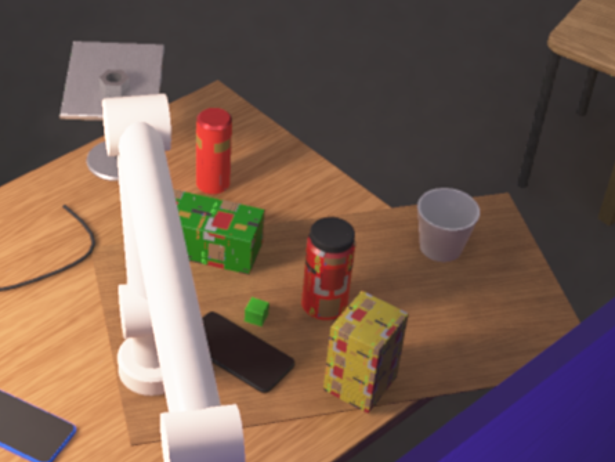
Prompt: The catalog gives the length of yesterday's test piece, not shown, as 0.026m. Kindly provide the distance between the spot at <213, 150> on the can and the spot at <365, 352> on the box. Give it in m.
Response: 0.46

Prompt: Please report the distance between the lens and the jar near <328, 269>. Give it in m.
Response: 1.71

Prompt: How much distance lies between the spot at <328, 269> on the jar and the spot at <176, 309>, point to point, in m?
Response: 0.41

